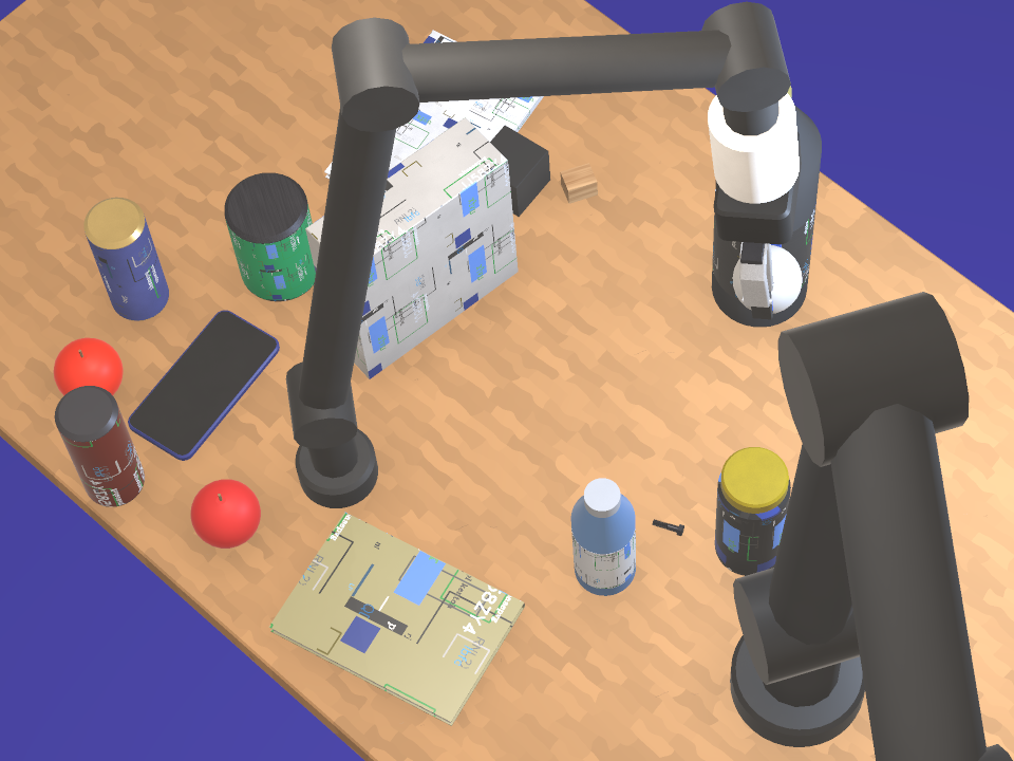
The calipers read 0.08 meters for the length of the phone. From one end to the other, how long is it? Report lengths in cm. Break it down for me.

Physical size: about 8.0 cm (as stated)
So the length is 8.0 cm.
